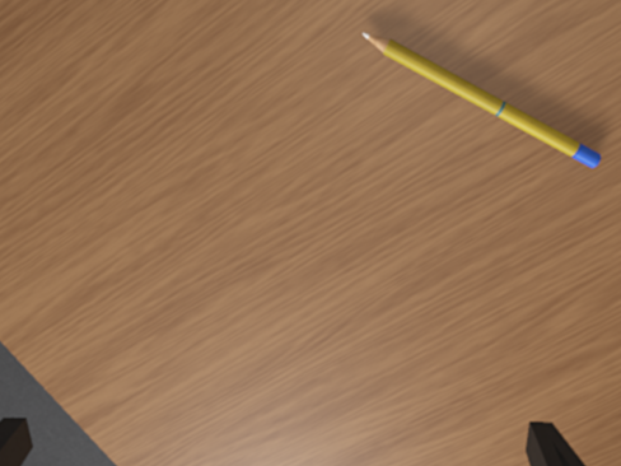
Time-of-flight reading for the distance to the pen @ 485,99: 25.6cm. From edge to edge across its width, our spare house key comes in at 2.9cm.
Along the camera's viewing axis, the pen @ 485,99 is 25.6cm out.
